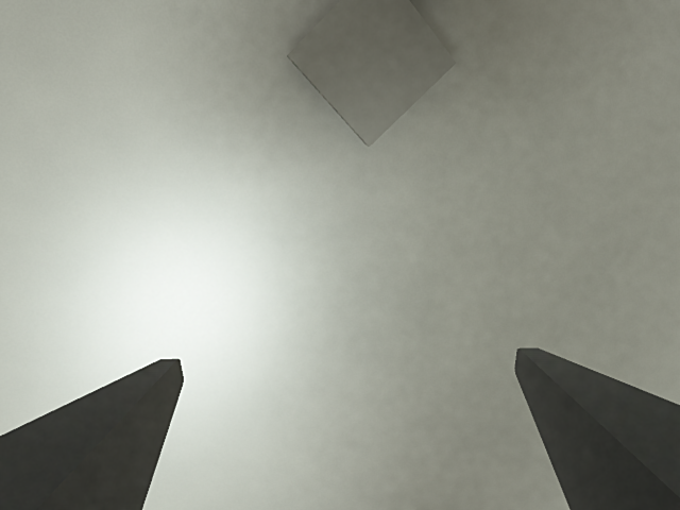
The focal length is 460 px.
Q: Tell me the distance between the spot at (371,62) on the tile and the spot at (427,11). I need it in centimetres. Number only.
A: 3.4
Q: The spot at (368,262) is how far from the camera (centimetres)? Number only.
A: 23
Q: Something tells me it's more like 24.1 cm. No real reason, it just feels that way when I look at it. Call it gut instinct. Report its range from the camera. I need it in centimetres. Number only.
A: 23
